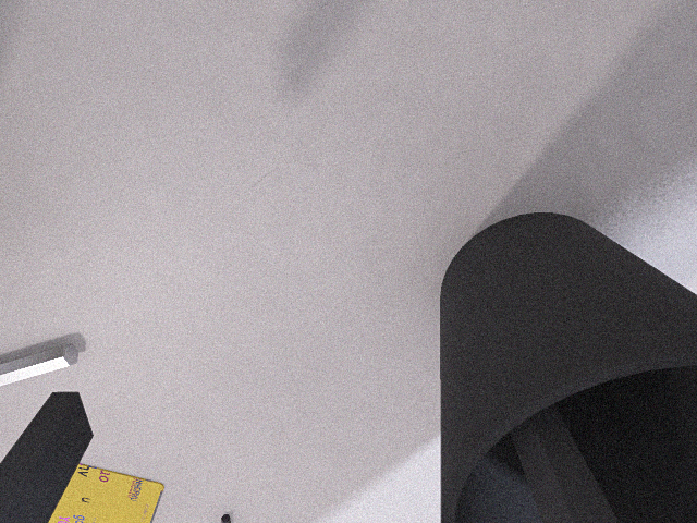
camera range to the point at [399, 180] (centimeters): 17
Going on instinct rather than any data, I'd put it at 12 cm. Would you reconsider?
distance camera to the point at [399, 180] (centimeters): 17
